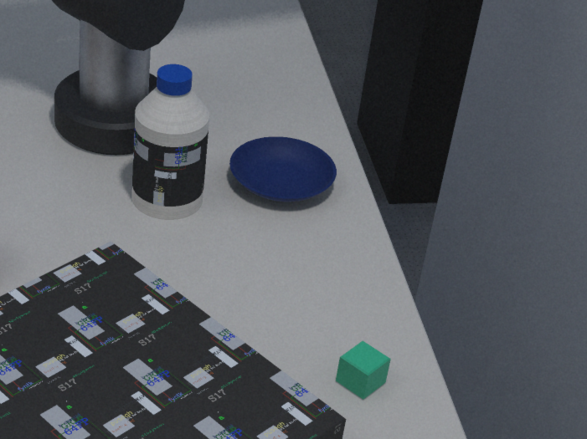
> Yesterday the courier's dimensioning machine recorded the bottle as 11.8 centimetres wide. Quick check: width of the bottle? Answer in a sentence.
The bottle has a width of 11.8 centimetres.
